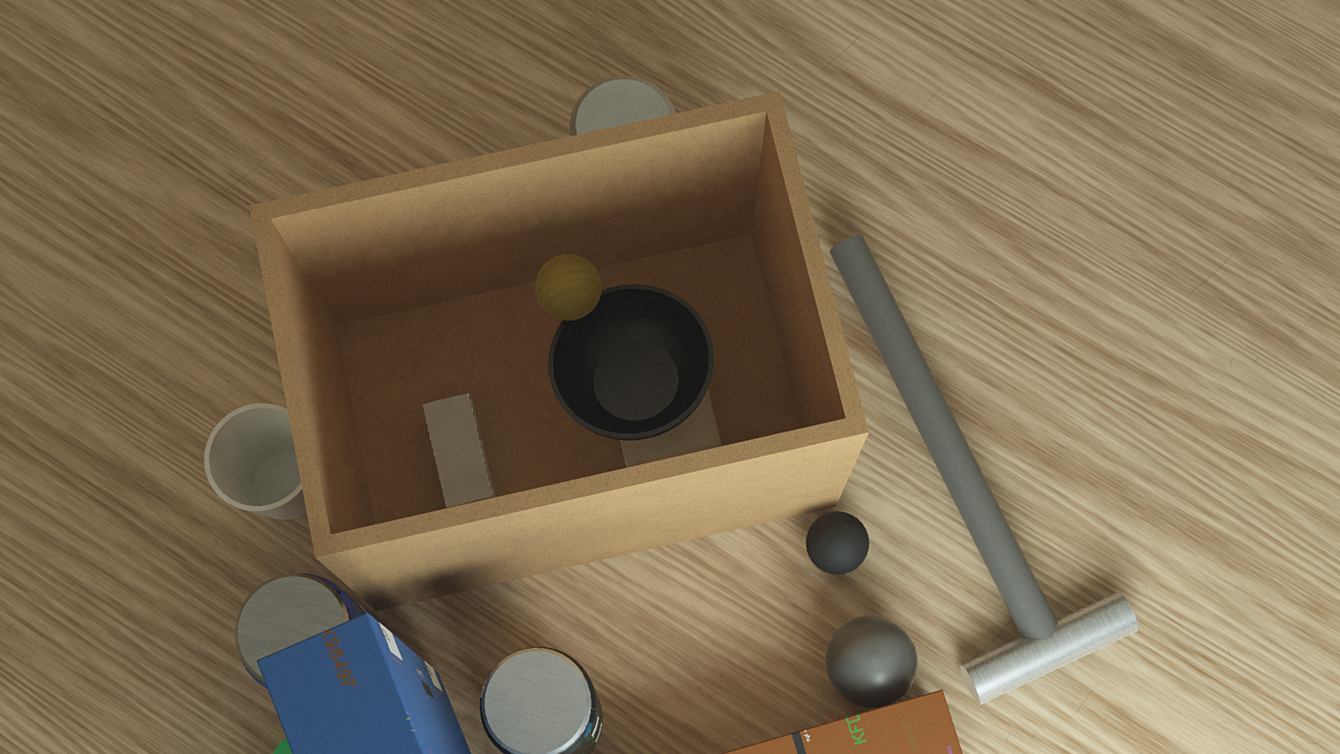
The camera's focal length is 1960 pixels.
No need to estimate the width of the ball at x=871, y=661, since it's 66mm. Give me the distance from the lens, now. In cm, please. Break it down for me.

Physical span = 6.6 cm (as stated)
Endpoints: (825, 661), (917, 661)
Span in the image = 917 − 825 = 92 px
Distance from the camera = focal length × physical span / span in the image = 1960 × 6.6 / 92 = 140.6 cm
